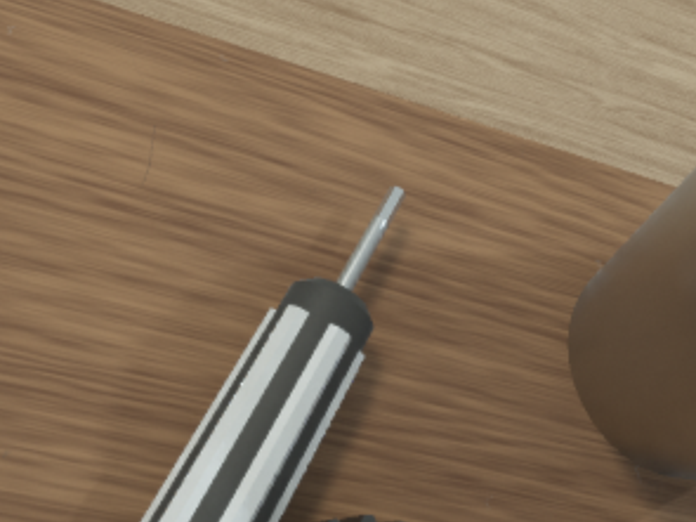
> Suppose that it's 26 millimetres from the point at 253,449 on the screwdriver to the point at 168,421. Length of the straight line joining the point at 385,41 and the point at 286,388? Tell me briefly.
Straight line: 858 millimetres.
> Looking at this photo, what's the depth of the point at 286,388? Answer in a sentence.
The depth is 131 millimetres.
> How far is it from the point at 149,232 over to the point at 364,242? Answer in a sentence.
I get 45 millimetres.
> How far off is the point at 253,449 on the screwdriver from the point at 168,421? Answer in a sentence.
It comes to 26 millimetres.
